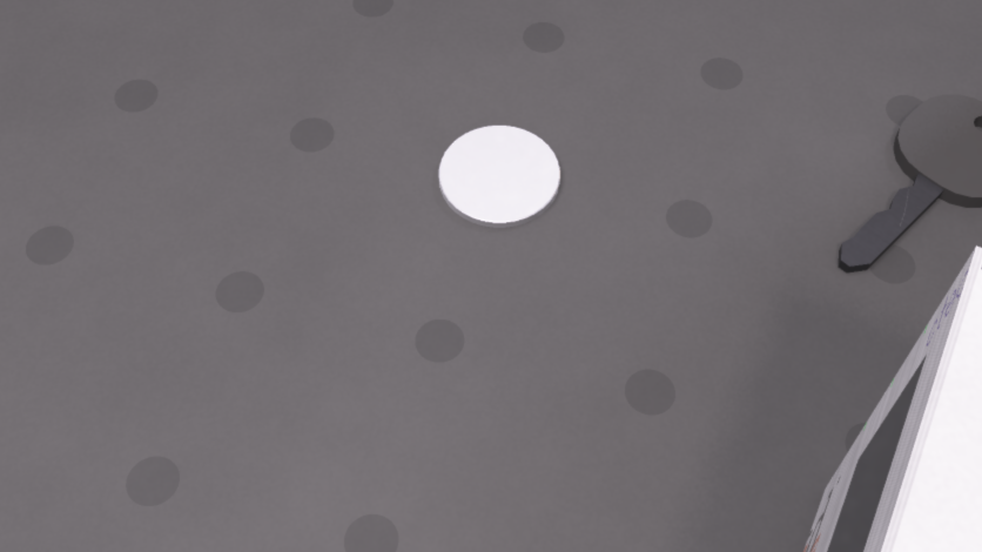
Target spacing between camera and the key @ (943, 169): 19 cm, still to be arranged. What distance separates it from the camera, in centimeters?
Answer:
21.1
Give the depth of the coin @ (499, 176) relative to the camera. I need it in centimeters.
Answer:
21.1
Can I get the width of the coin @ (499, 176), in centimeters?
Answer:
2.1
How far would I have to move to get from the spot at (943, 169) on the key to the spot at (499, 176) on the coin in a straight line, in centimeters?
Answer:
7.9
